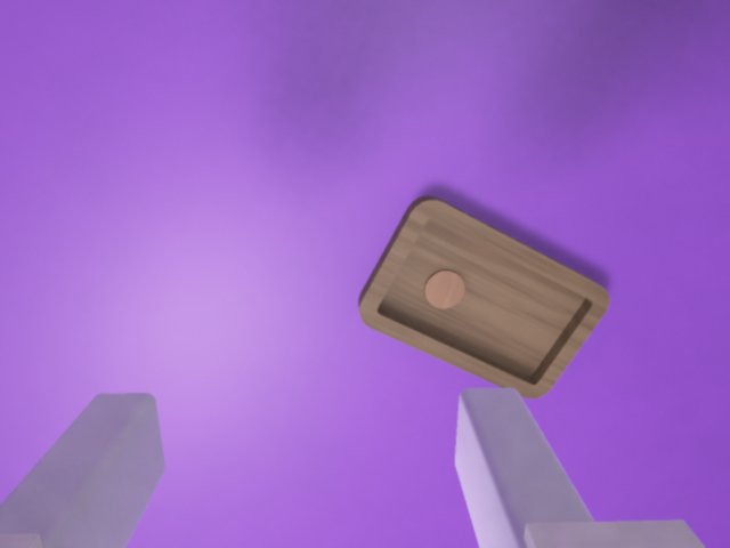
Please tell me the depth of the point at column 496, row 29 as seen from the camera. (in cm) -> Approx. 19.9 cm
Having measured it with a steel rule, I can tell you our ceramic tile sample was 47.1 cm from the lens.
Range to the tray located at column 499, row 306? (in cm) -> Approx. 23.5 cm
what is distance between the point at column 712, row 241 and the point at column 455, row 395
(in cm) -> Approx. 13.9 cm
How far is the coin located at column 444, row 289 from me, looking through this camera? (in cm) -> Approx. 22.8 cm
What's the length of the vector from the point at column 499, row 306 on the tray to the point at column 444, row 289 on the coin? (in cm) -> Approx. 2.8 cm
